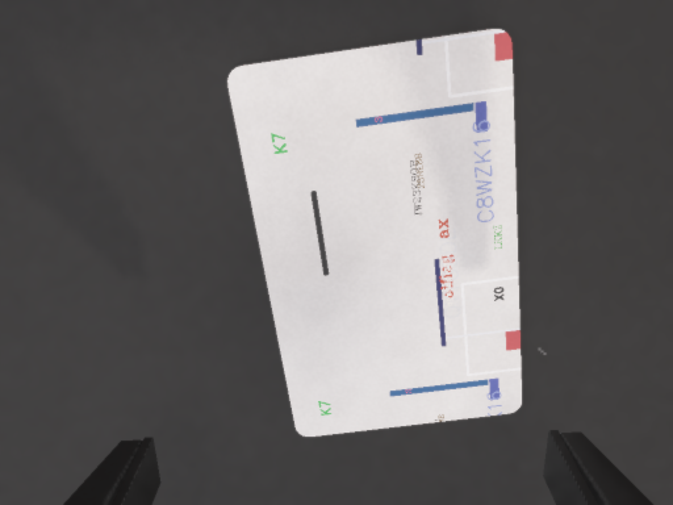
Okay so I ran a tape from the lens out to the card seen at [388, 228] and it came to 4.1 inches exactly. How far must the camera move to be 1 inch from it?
It works out to 3.1 inches.
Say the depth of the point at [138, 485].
It's 3.1 inches away.
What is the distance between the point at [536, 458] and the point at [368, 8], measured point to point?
It comes to 3.8 inches.
